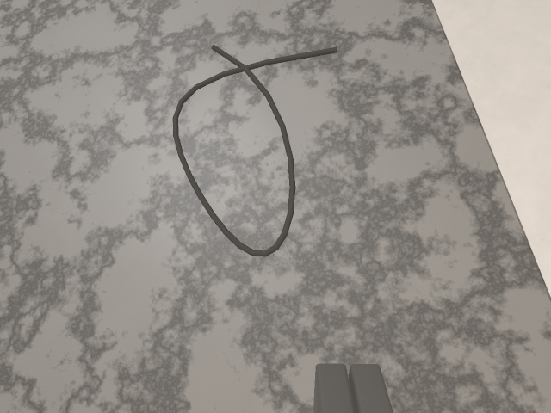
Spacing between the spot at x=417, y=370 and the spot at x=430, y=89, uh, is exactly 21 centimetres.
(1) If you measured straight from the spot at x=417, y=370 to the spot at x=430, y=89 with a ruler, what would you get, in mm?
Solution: 210
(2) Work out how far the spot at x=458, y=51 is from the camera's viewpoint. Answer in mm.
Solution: 1059
